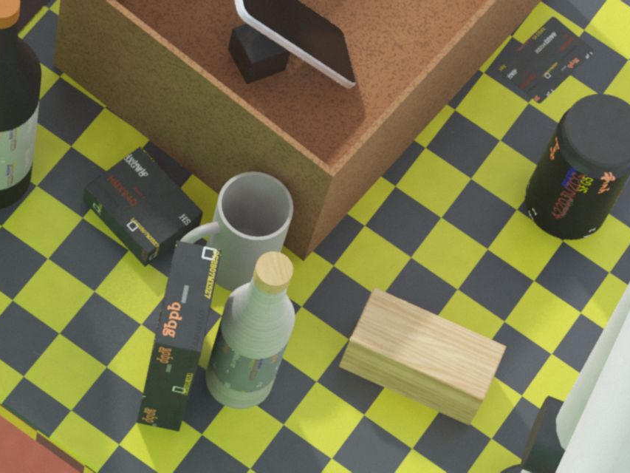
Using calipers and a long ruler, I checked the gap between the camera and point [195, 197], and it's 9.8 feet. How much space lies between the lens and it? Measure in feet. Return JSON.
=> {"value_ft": 9.8}
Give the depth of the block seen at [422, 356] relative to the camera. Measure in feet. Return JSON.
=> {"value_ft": 9.3}
